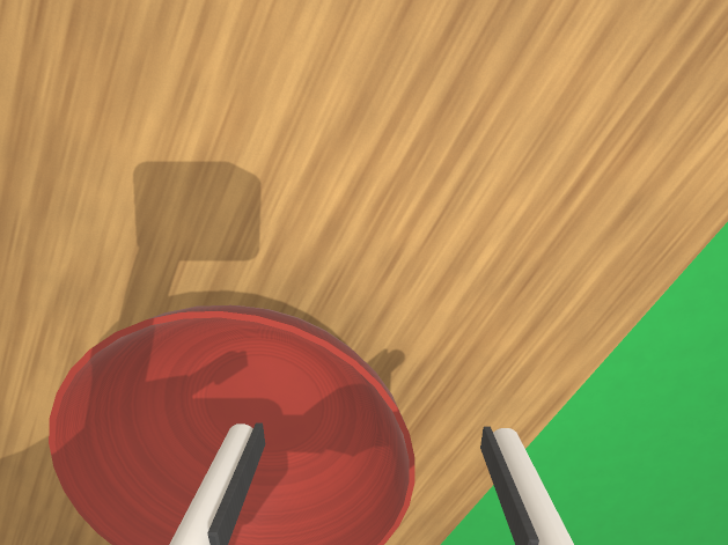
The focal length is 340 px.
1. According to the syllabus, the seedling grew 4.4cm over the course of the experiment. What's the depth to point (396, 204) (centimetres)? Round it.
18cm
